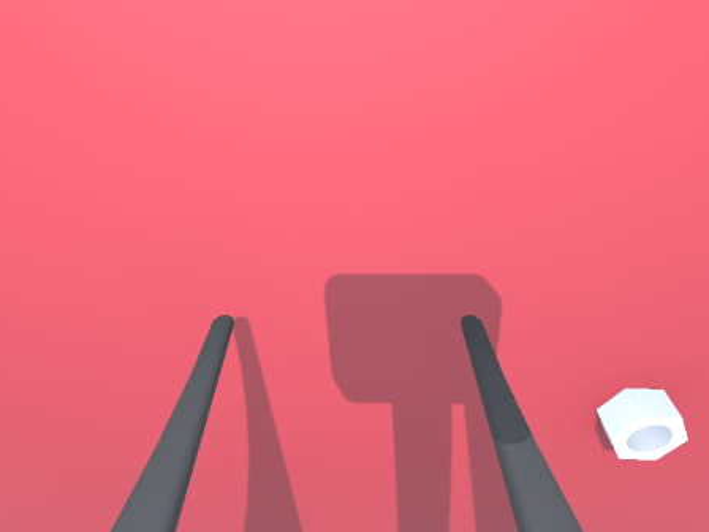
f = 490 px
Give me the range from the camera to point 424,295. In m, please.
roughly 0.127 metres
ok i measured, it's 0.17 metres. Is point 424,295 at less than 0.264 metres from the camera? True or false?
true
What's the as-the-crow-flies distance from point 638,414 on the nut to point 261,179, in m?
roughly 0.161 metres
